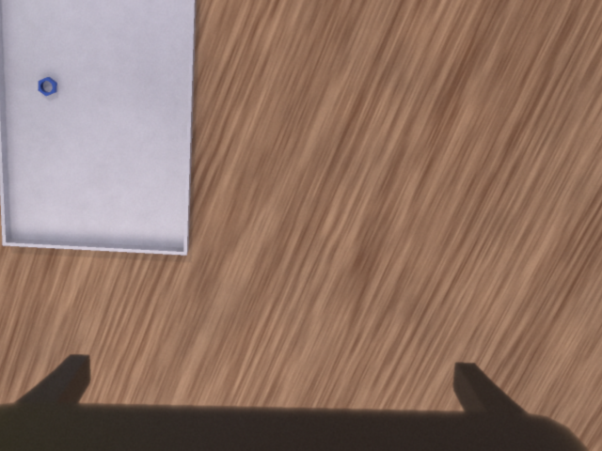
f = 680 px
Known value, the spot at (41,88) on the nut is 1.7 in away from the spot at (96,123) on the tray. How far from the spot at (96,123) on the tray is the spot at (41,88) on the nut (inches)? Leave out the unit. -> 1.7
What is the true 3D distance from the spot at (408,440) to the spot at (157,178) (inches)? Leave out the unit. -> 16.9
